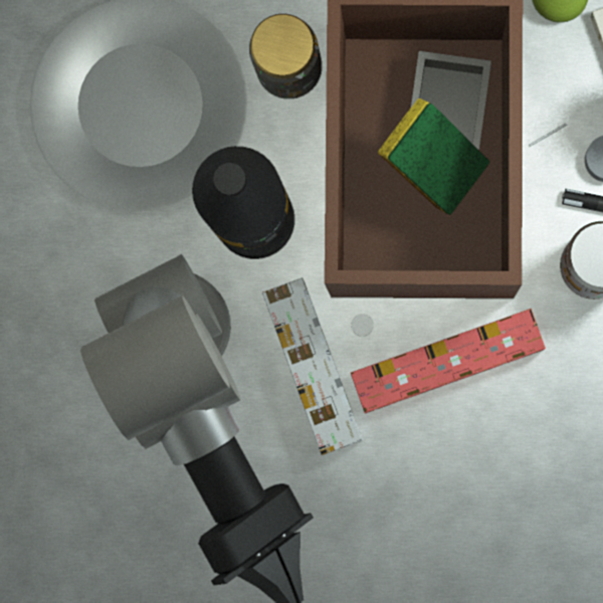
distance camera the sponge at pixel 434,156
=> Approximately 208 centimeters
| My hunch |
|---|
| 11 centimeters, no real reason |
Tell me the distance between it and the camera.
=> Approximately 208 centimeters
